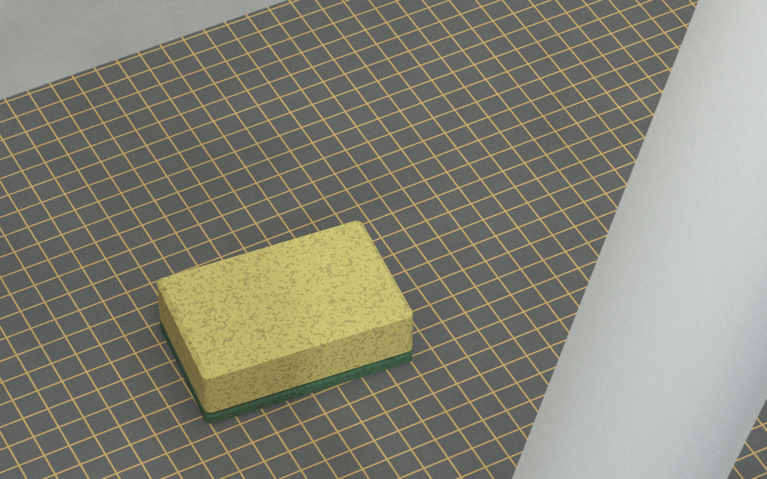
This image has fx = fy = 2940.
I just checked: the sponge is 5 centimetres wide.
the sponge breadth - 5 centimetres.
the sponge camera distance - 92 centimetres.
